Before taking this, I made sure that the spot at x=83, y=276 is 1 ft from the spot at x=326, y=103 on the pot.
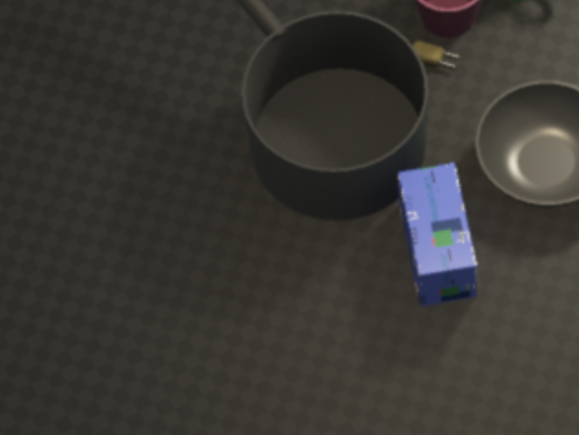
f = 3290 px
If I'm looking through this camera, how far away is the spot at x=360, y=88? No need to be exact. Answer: About 11 ft.
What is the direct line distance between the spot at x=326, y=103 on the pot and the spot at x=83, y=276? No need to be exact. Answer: 1 ft.
